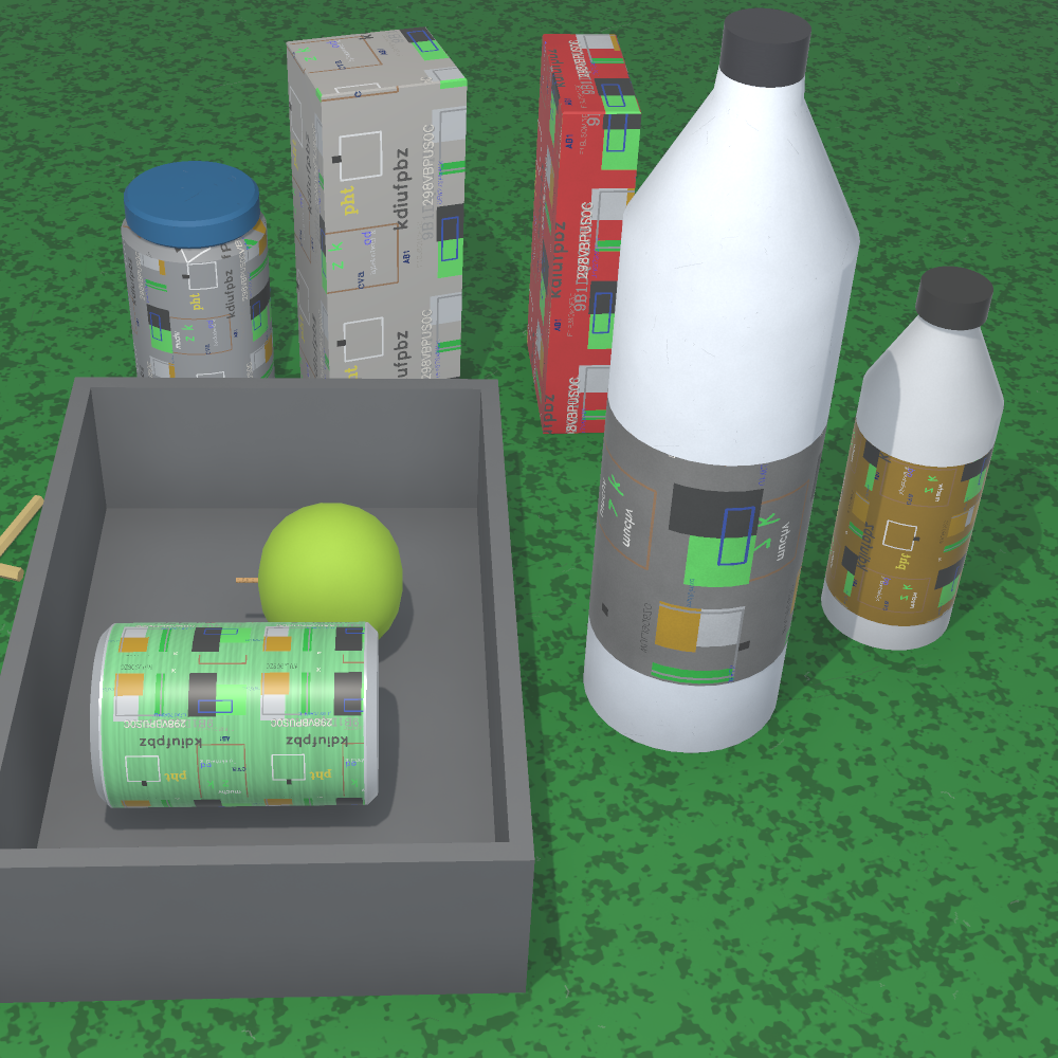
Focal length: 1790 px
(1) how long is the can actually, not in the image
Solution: 11cm
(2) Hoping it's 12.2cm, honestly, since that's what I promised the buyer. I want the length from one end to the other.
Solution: 11cm
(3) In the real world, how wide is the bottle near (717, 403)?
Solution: 8.5cm
